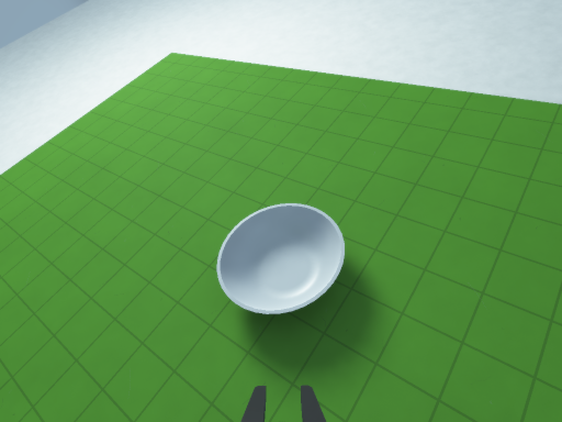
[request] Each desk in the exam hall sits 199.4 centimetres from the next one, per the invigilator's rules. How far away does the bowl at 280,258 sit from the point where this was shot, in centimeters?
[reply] 33.4 centimetres, roughly.
